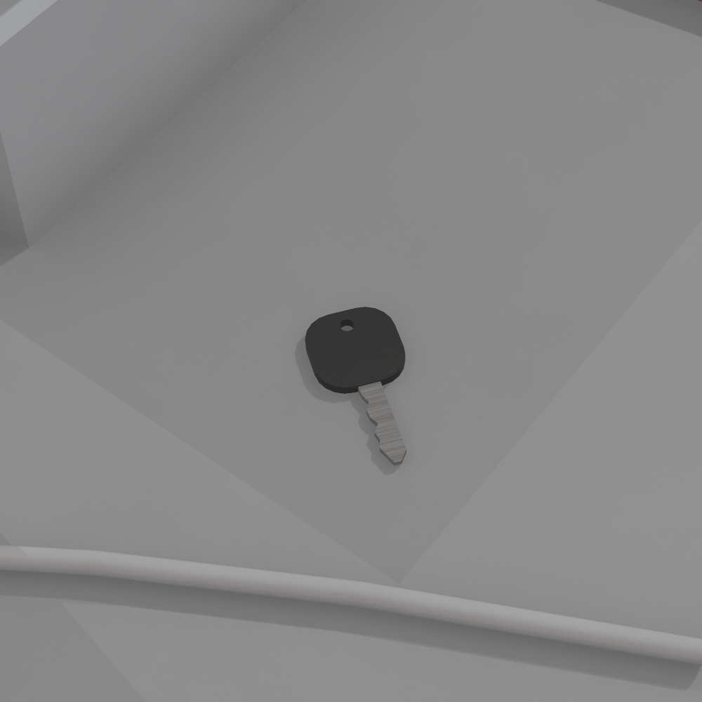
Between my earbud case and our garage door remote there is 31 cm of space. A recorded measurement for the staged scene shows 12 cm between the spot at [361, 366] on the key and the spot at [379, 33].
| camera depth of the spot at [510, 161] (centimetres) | 46.5 |
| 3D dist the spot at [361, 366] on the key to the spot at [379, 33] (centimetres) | 12 |
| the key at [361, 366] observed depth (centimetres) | 42.2 |
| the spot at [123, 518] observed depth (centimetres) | 40 |
